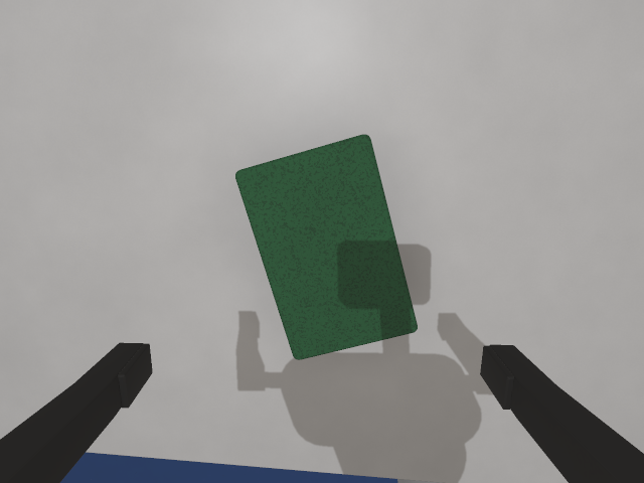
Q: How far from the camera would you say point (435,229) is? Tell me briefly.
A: I'd estimate 25.4 centimeters.
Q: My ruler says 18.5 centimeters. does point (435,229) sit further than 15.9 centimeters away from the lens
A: yep
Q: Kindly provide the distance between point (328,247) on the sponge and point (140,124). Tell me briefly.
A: I get 9.6 centimeters.
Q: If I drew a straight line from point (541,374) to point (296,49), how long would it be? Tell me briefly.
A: It comes to 14.5 centimeters.
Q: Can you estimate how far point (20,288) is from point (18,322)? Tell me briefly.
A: 1.8 centimeters
